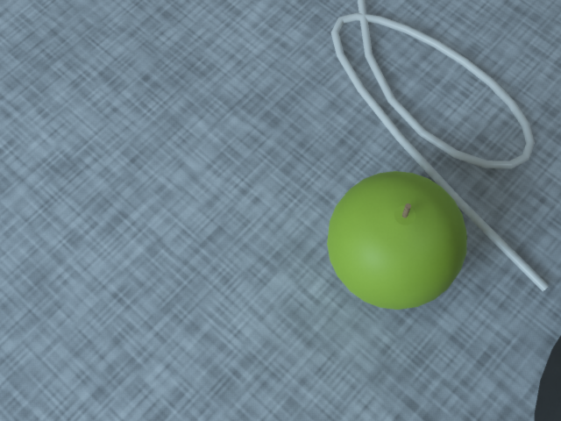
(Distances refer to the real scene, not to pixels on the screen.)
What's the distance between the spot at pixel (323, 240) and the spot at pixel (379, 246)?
Around 66 mm, point to point.
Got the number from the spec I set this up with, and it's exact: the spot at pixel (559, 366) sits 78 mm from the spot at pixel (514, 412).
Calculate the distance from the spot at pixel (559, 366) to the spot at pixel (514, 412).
78 mm
